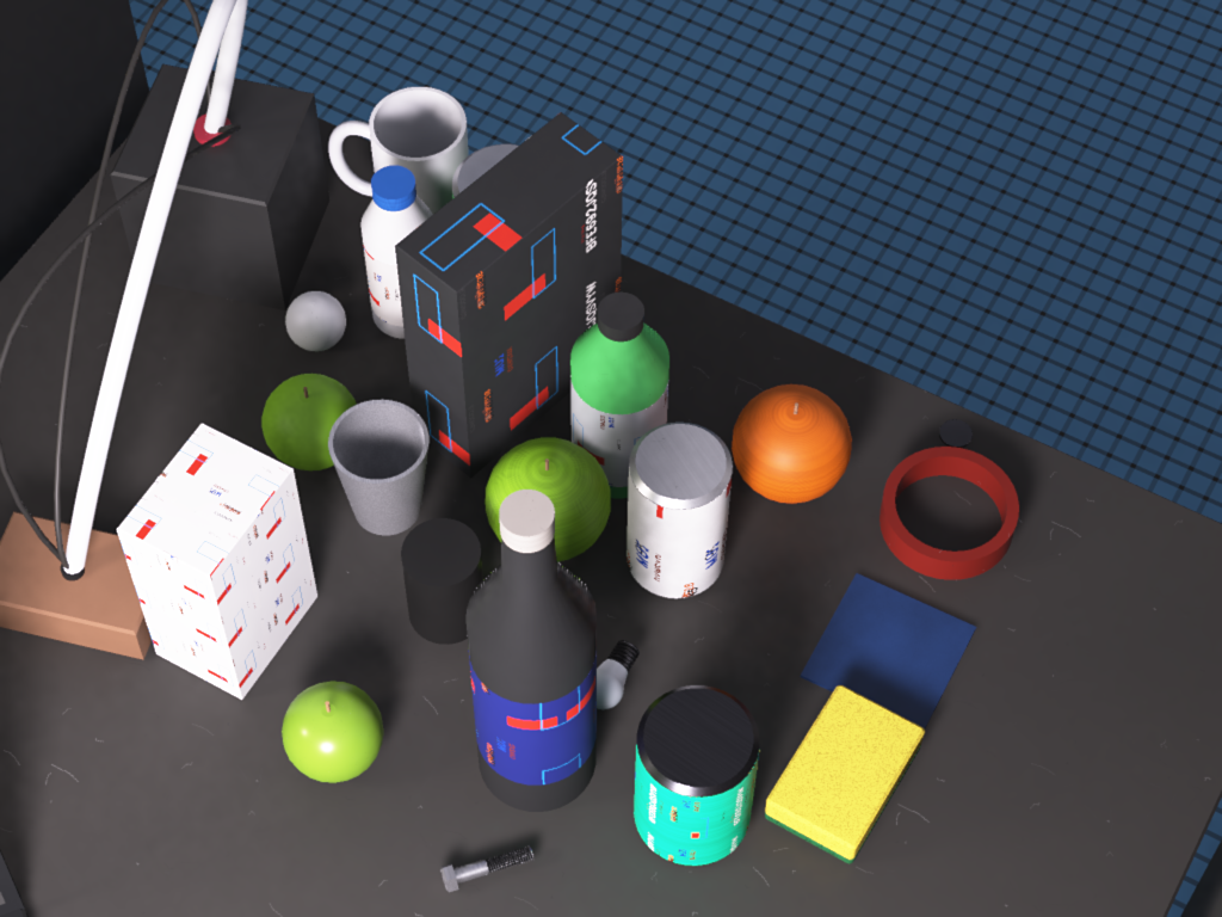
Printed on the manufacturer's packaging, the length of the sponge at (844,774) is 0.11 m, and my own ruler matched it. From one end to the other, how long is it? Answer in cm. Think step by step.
Real size = 11.0 cm (from the question)
There's nothing to calculate: the length is 11.0 cm.
